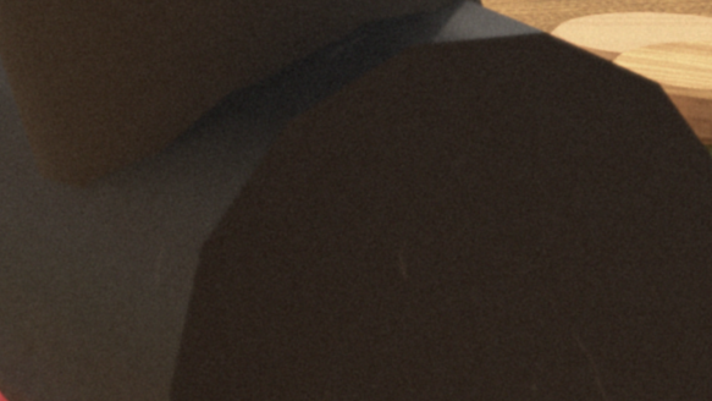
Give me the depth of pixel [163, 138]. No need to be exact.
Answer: 57 centimeters
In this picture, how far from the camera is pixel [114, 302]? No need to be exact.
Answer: 57 centimeters
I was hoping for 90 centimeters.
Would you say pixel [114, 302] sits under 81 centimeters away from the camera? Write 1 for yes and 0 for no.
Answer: 1
